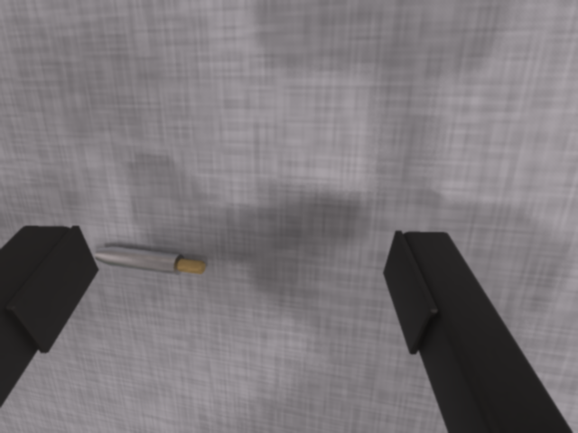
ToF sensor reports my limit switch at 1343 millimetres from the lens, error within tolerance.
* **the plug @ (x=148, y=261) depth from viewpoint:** 135 millimetres
